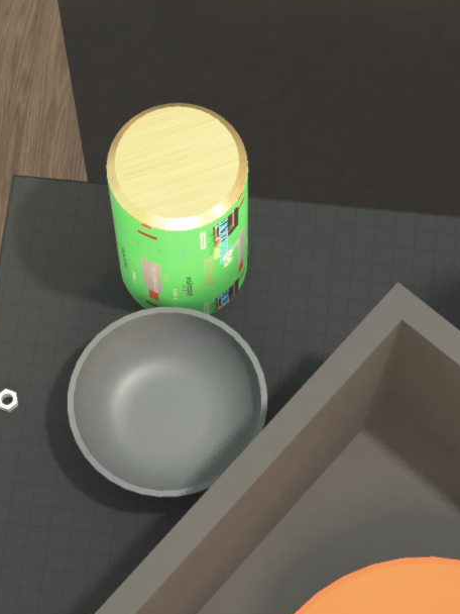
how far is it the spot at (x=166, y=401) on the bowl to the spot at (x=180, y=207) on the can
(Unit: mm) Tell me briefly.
130 mm

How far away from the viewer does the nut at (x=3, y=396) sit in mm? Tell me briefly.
Maybe 1003 mm.

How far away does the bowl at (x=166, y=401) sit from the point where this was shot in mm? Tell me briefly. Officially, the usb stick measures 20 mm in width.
Looks like 1000 mm.

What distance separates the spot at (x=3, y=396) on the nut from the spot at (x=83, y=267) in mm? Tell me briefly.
It's about 82 mm.

